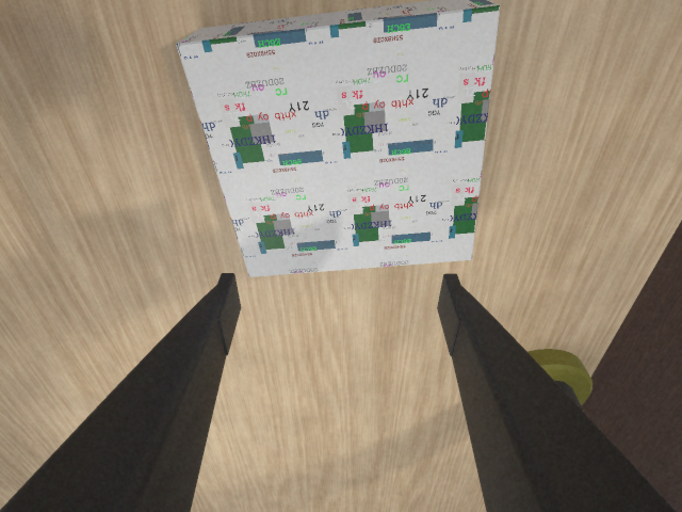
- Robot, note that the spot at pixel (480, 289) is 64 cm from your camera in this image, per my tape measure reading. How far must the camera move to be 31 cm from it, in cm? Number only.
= 33
